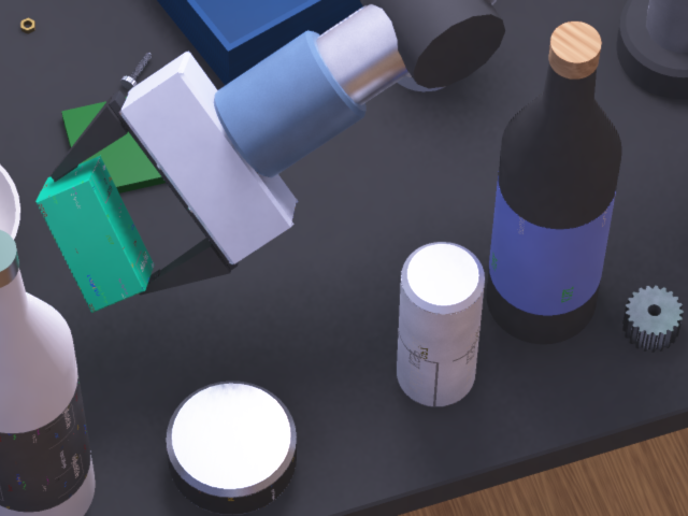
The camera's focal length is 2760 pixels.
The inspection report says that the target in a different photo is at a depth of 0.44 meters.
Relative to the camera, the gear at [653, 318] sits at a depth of 1.86 meters.
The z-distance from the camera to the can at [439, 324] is 1.75 meters.
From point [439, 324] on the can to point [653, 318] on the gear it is 0.18 meters.
